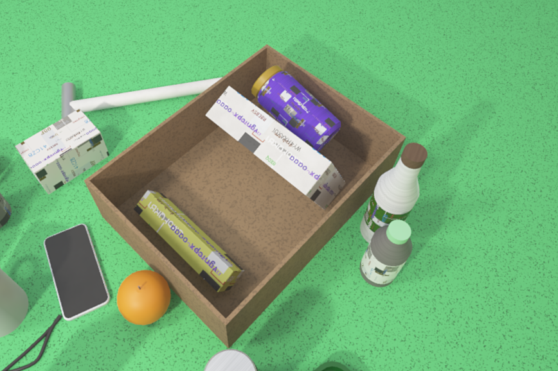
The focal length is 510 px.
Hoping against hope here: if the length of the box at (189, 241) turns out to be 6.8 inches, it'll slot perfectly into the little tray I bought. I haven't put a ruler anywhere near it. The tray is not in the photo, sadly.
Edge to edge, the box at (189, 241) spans 1.9 inches.
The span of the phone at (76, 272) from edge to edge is 2.8 inches.
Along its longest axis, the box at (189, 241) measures 7.8 inches.
